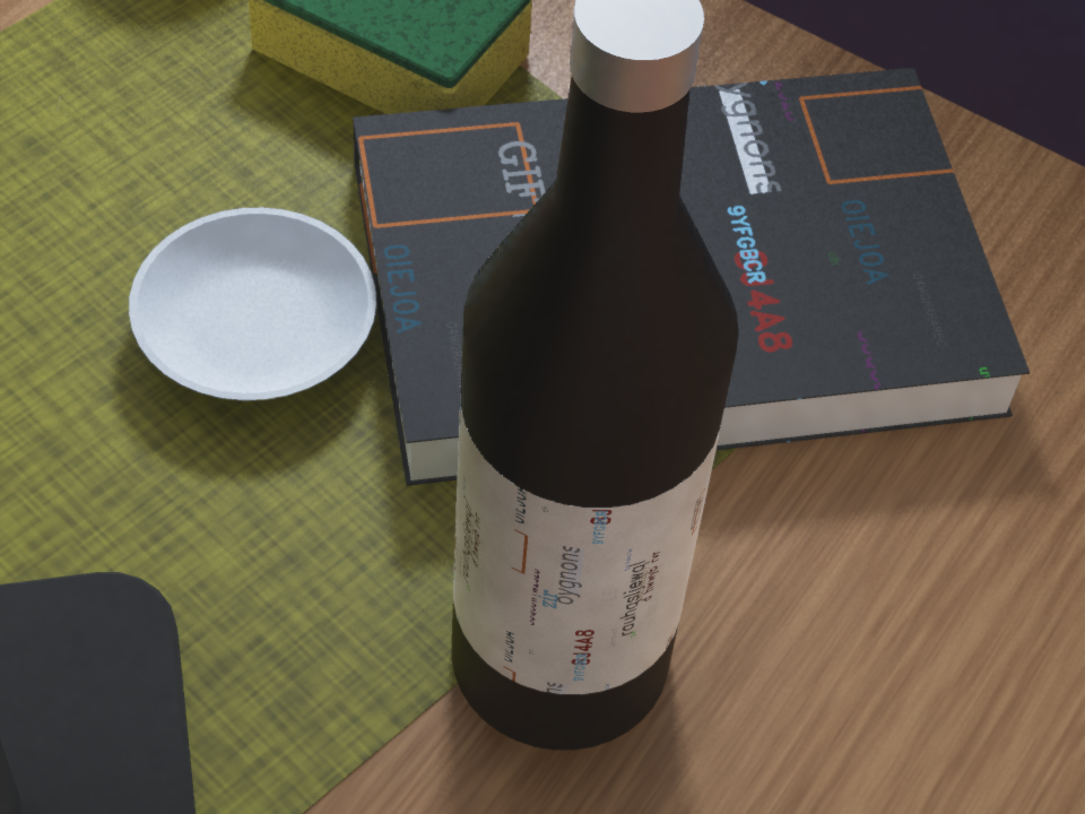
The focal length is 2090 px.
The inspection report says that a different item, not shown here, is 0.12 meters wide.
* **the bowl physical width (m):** 0.091
